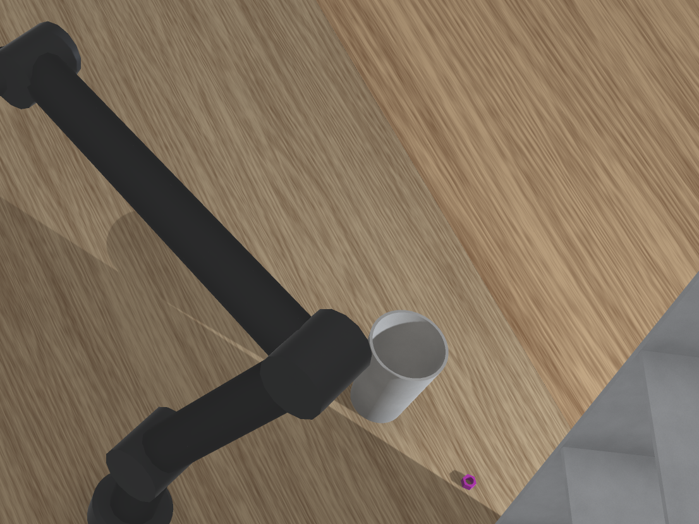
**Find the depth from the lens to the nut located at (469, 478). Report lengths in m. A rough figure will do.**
approx. 1.7m

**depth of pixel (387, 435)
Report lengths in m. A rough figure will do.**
approx. 1.7m

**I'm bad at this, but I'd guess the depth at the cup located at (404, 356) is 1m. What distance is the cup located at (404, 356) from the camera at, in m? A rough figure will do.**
approx. 1.7m

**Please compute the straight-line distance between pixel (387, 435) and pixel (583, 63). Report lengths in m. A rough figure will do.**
approx. 1.6m

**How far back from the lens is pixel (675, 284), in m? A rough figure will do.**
approx. 3m

